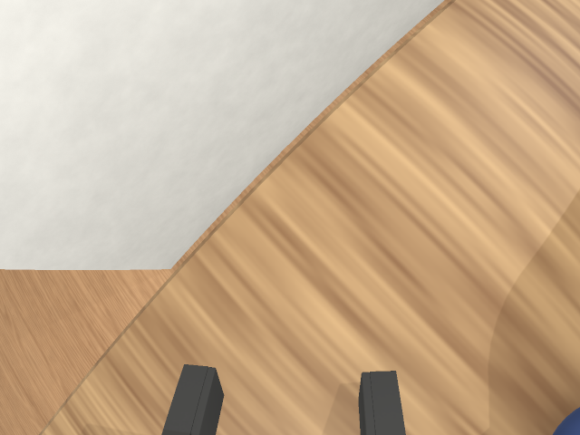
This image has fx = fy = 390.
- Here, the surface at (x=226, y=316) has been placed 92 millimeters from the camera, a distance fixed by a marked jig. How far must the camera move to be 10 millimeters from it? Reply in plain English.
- That comes to 82 millimeters.
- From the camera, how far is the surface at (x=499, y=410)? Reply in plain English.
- The camera is 73 millimeters from the surface at (x=499, y=410).
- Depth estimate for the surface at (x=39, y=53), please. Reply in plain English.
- It's 245 millimeters away.
